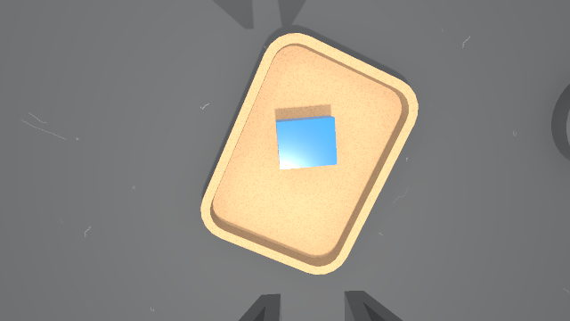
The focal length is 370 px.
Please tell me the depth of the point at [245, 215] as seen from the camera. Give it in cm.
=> Maybe 32.9 centimeters.
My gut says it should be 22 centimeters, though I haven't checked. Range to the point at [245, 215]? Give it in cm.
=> Estimated at 32.9 centimeters.
